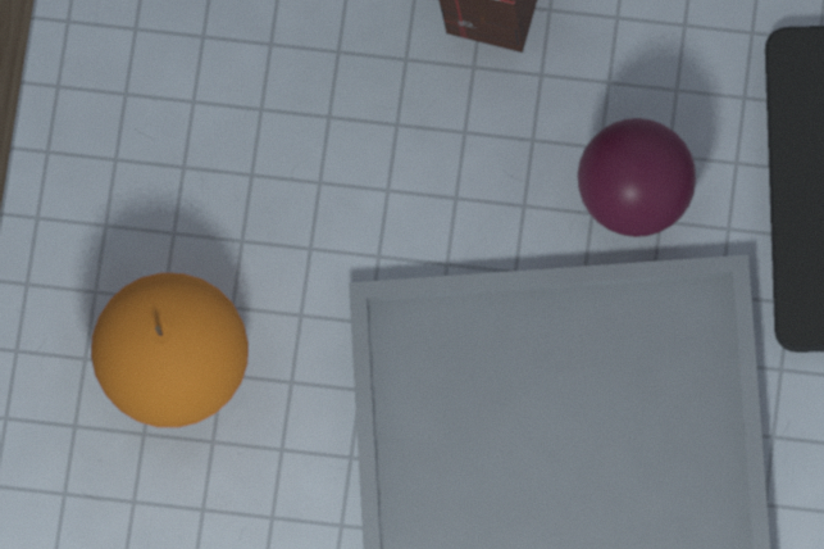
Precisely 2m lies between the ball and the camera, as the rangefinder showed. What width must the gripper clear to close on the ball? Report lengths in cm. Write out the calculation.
Distance = 200.0 cm, as given
Opposite edges: (578, 177), (695, 177)
Apparent span = 695 - 578 = 117 px
Focal length ≈ 4290 px
Real span = distance × apparent span / focal length = 200.0 × 117 / 4290 = 5.5 cm
